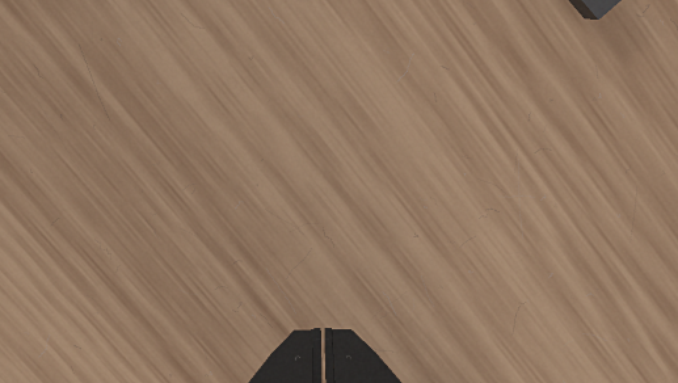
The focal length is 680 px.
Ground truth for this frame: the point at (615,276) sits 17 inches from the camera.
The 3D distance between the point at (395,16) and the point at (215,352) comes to 10 inches.
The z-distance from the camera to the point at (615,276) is 17 inches.
